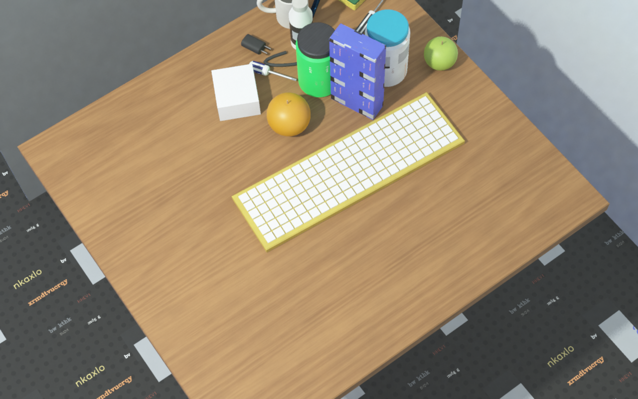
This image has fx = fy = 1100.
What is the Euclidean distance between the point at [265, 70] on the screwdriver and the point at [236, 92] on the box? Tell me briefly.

Roughly 0.09 m in a straight line.

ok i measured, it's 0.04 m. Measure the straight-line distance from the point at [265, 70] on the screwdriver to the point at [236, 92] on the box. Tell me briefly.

0.04 m, going by the figure you gave.

